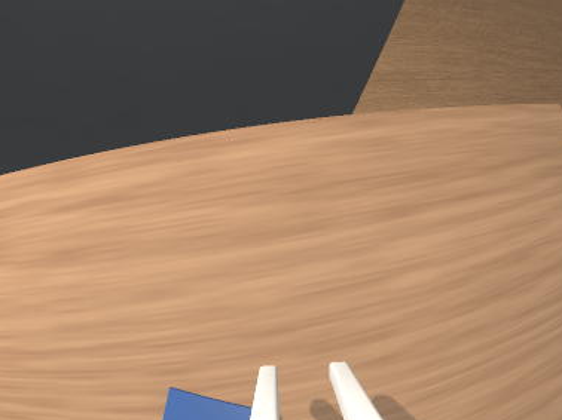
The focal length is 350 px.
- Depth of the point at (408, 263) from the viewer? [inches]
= 6.1
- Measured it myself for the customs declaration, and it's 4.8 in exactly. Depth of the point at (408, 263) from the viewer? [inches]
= 4.8
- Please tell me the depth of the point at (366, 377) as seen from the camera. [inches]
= 4.3
